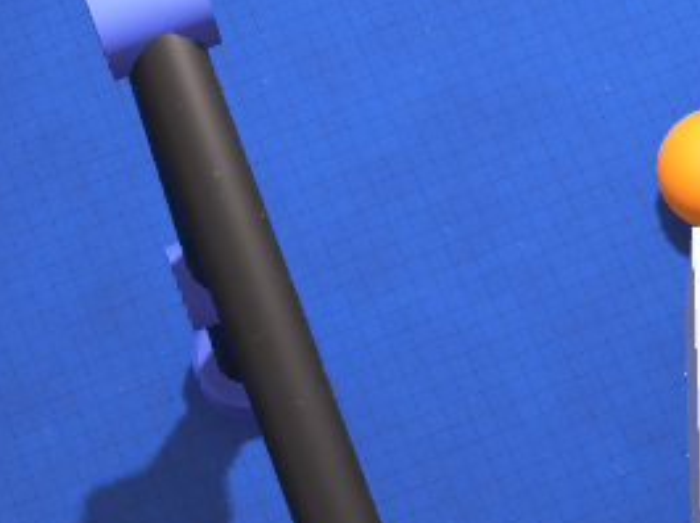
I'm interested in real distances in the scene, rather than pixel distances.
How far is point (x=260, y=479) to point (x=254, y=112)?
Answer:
Roughly 0.26 m.
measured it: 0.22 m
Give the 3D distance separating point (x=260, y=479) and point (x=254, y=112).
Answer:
0.22 m.
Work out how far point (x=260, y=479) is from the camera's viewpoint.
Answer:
Roughly 2.01 m.
